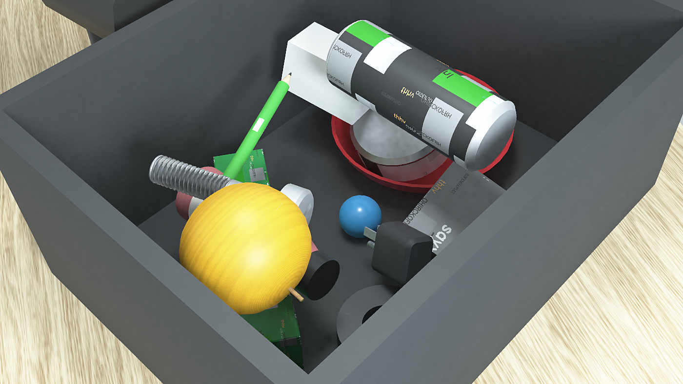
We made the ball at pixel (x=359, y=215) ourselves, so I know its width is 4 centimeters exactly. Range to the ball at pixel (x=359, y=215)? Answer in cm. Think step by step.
Actual size = 4.0 cm (from the question)
Endpoints: (342, 227), (377, 205)
Size in the image = √((377 − 342)² + (227 − 205)²) = 41 px
Focal length ≈ 780 px
Distance from the camera = focal length × actual size ÷ size in the image = 780 × 4.0 ÷ 41 = 76.1 cm
